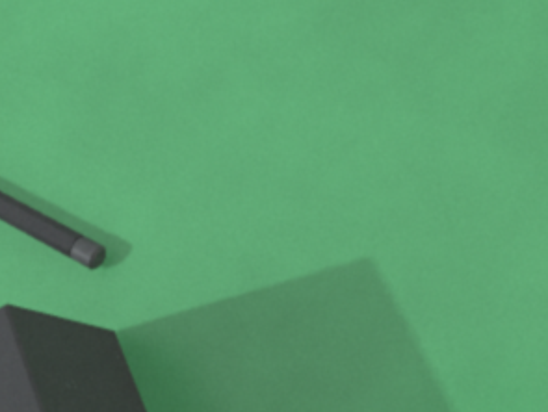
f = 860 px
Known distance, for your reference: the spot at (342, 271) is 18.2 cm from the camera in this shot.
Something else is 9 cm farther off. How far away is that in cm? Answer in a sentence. That comes to 27.2 cm.
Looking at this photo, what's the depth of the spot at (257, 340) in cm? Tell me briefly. 18.3 cm from the camera.
